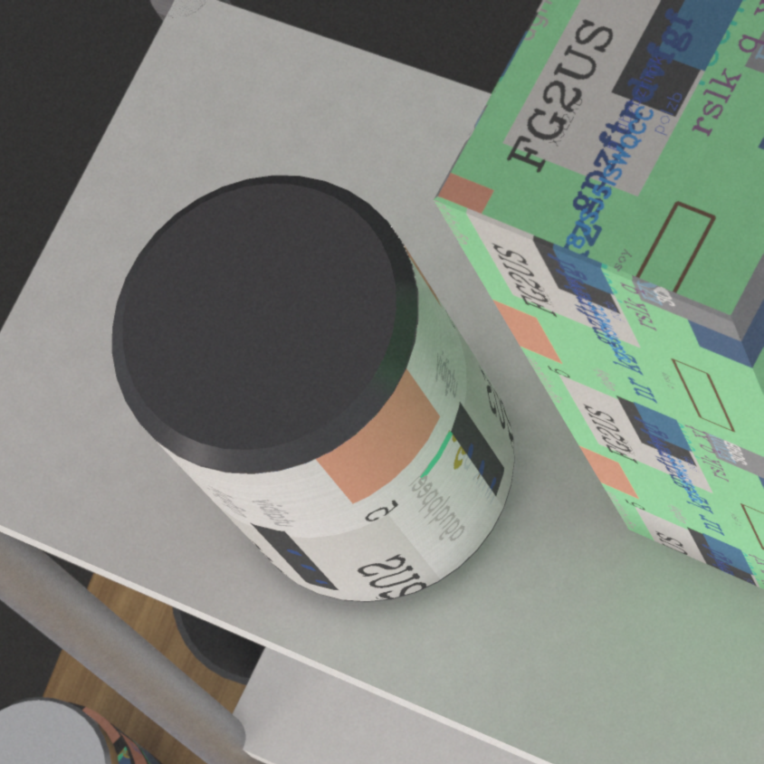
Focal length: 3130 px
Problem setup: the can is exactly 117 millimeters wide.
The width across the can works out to 117 millimeters.
